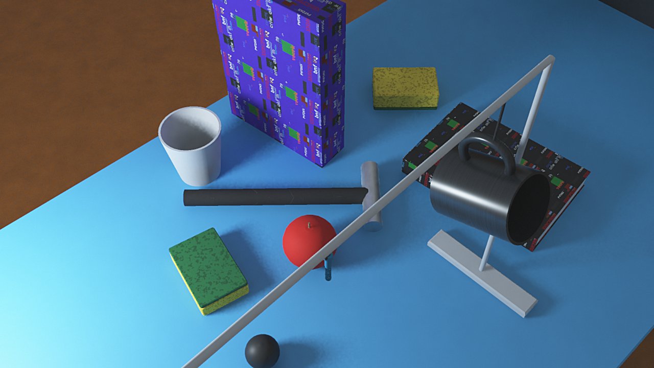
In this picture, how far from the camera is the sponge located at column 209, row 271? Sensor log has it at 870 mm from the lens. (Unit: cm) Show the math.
Distance ≈ 87.0 cm (as stated)
So the depth is 87.0 cm.
